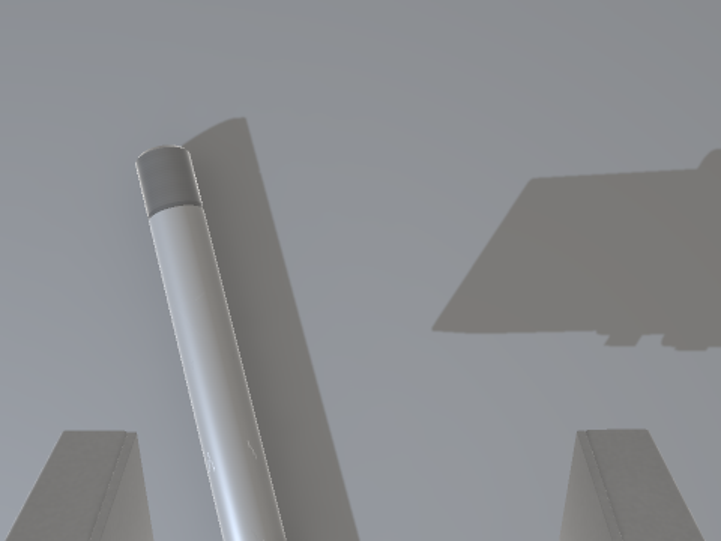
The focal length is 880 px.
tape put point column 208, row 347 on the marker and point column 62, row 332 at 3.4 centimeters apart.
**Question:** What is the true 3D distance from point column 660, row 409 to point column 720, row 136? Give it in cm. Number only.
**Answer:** 5.7

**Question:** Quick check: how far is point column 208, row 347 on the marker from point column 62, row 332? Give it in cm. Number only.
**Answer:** 3.4

